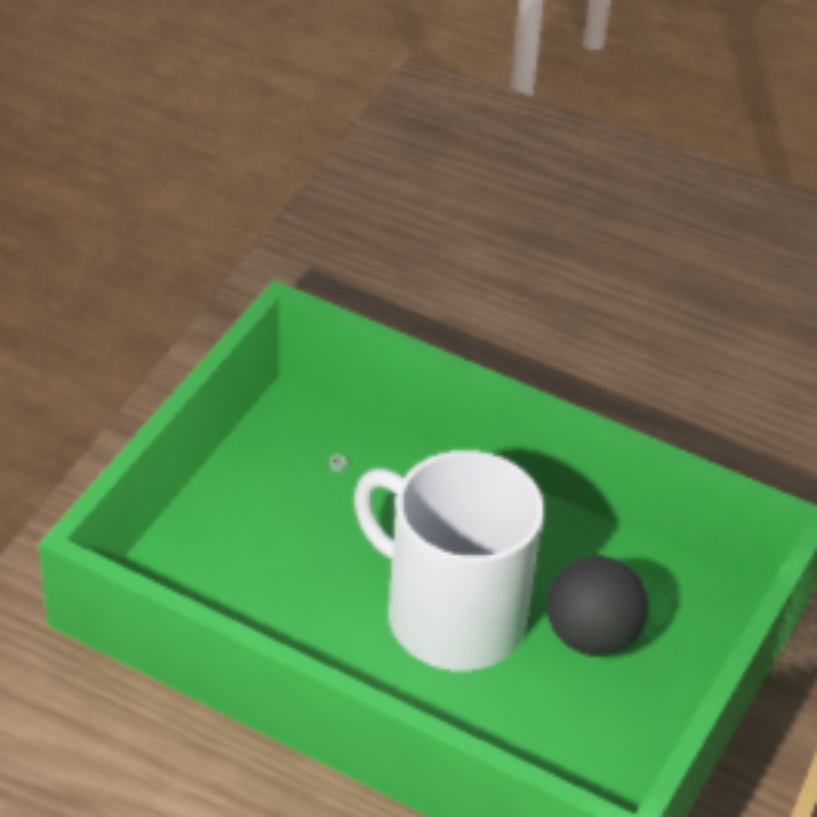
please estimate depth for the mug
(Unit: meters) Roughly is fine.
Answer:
1.3 metres
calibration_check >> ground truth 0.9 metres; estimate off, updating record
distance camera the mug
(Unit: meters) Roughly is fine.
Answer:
0.9 metres
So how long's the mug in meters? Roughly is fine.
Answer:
0.1 metres
